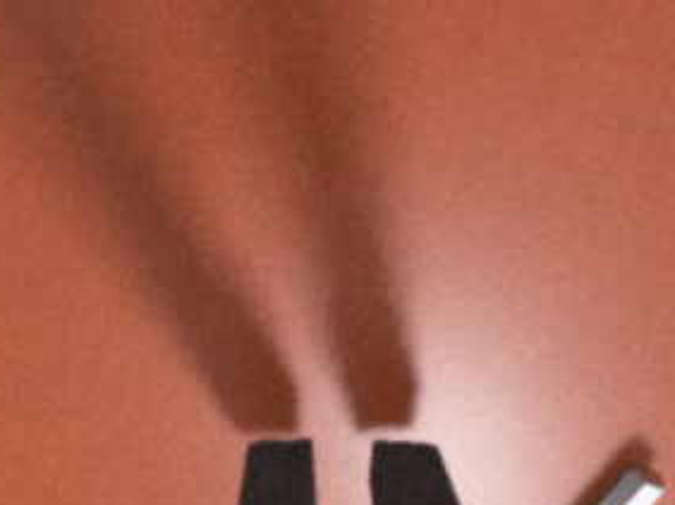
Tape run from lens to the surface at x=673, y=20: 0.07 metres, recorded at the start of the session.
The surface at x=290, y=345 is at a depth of 0.08 metres.
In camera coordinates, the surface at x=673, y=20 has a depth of 0.07 metres.
